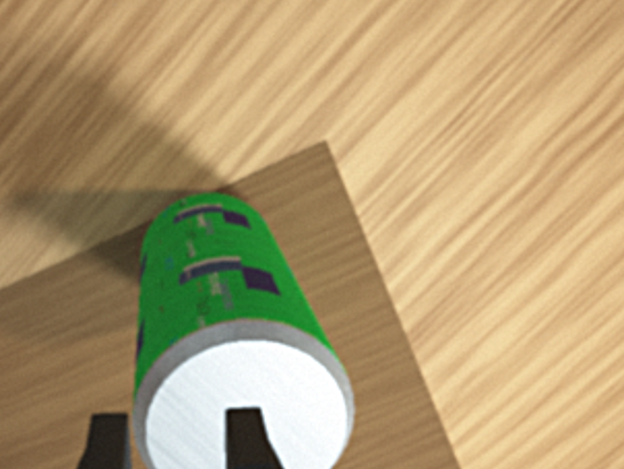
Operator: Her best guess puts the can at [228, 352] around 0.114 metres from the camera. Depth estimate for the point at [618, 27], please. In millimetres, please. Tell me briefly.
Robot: 291 mm from the camera.
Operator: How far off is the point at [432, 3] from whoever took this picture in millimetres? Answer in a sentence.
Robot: I'd estimate 262 mm.
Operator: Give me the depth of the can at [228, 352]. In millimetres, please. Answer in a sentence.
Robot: I'd say 159 mm.
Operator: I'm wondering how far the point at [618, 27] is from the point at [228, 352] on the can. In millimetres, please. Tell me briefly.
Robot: approx 247 mm
